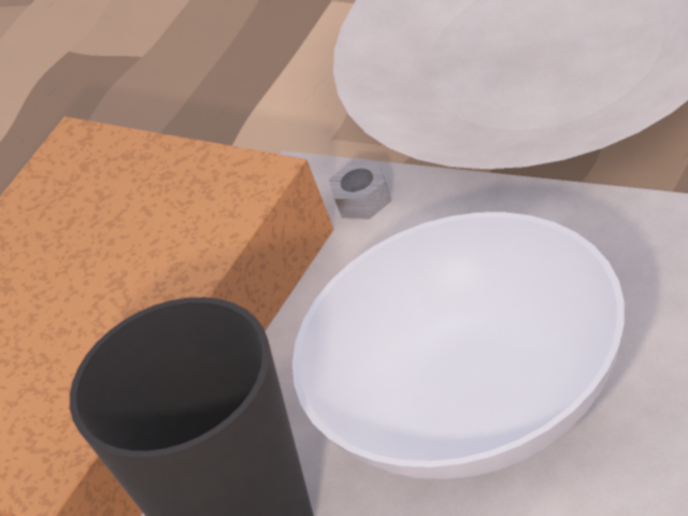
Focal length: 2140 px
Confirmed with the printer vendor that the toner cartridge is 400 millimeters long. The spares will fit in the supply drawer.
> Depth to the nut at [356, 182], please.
1038 millimeters
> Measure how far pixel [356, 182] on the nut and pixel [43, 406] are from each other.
204 millimeters
